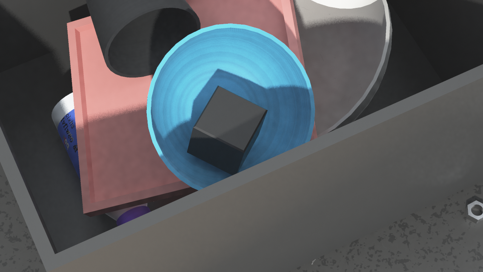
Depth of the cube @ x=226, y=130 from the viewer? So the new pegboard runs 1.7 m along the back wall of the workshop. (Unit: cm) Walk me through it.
Physical size ≈ 4.5 cm
Edge pixels: (199, 117), (253, 144)
Size in pixels = √((253 − 199)² + (144 − 117)²) = 60 px
Focal length ≈ 1010 px
Depth = focal length × physical size ÷ size in pixels = 1010 × 4.5 ÷ 60 = 75.8 cm
